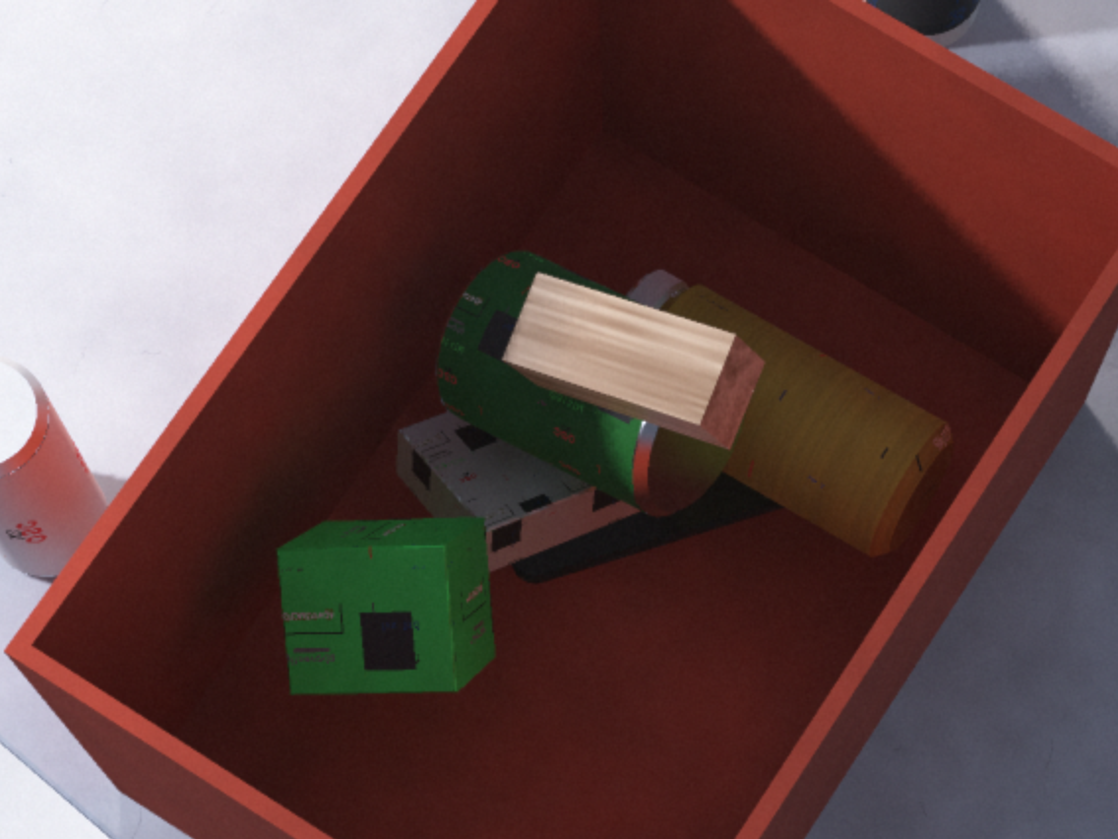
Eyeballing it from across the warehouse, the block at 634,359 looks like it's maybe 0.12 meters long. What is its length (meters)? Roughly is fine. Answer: 0.09 meters.
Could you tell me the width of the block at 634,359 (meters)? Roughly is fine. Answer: 0.04 meters.
